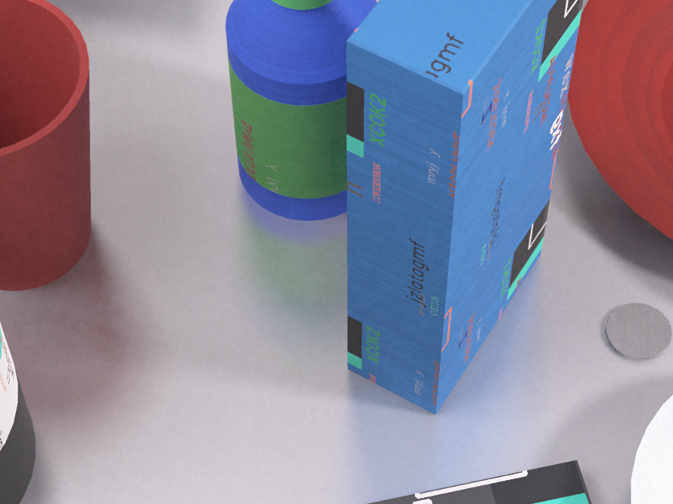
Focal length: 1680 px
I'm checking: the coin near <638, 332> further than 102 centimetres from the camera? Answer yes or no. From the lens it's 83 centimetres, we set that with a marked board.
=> no
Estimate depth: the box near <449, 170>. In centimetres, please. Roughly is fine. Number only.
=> 65
